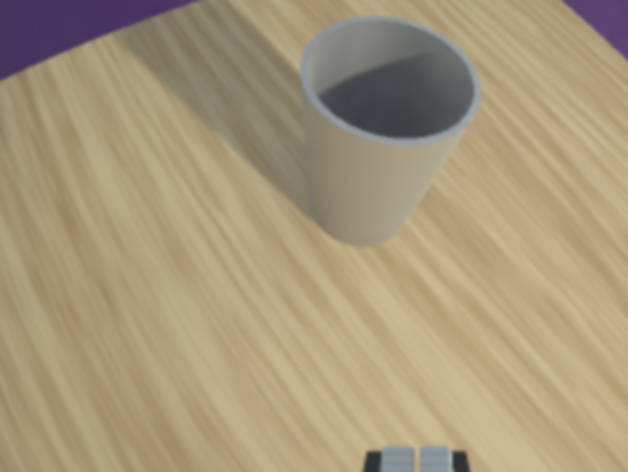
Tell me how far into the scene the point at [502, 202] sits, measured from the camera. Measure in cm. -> Estimated at 32 cm.
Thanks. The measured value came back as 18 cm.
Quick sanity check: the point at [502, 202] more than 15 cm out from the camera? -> yes
